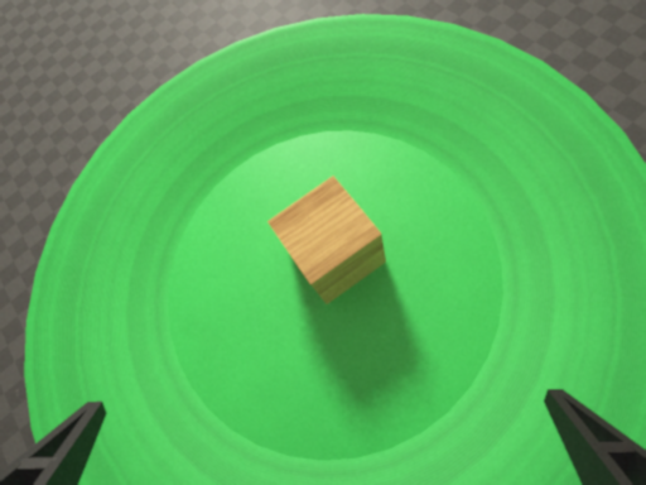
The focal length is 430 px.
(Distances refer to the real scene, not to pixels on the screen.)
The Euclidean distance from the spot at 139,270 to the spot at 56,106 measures 145 millimetres.
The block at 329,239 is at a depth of 162 millimetres.
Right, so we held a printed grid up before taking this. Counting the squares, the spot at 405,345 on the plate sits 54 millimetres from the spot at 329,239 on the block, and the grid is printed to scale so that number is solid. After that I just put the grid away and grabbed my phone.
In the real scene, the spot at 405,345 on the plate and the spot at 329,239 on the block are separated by 54 millimetres, point to point.
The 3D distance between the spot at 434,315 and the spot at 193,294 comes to 109 millimetres.
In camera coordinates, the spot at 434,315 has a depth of 175 millimetres.
